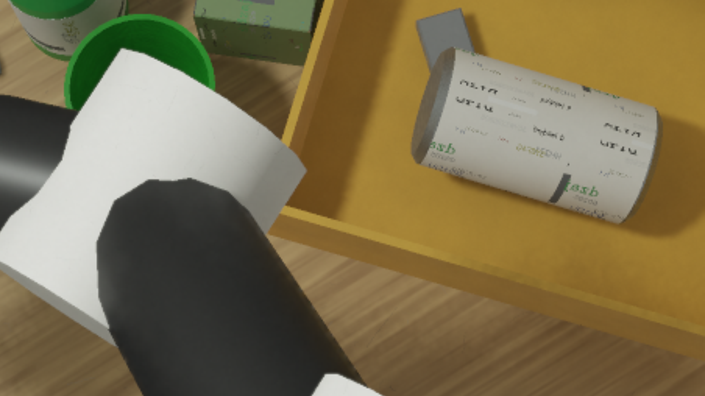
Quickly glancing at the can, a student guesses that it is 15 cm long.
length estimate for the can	12.9 cm.
